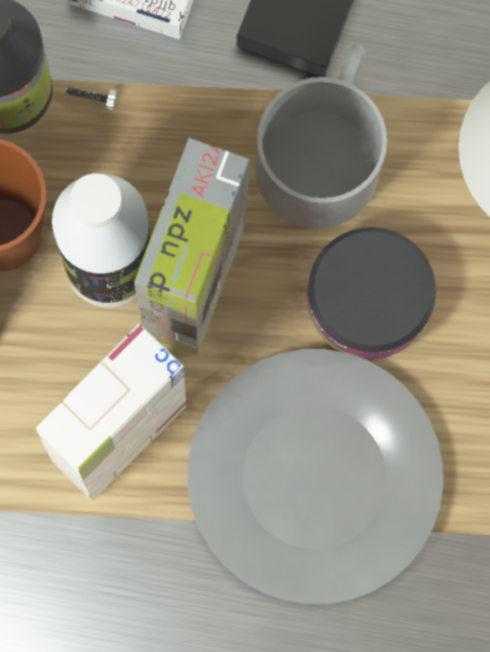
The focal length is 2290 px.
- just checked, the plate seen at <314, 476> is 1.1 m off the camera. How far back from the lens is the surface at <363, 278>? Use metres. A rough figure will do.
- The camera sees the surface at <363, 278> at a depth of 1.1 m.
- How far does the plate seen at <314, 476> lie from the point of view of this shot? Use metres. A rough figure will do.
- The plate seen at <314, 476> is at a depth of 1.1 m.
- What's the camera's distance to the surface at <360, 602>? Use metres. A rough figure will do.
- The camera sees the surface at <360, 602> at a depth of 1.1 m.
